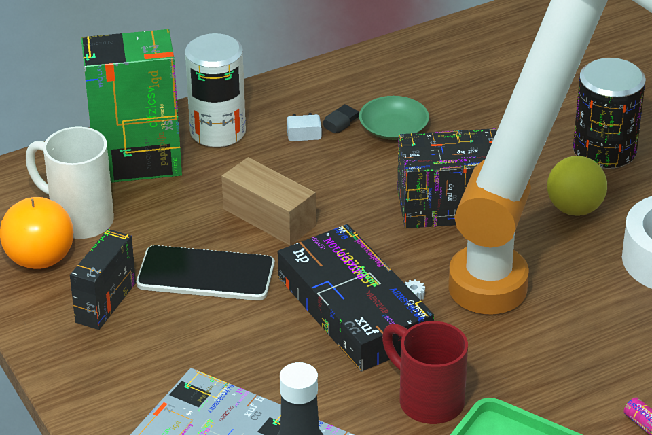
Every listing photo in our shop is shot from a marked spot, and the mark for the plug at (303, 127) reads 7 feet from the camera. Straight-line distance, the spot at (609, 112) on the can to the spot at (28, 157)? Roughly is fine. about 2 feet
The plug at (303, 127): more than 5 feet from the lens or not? yes
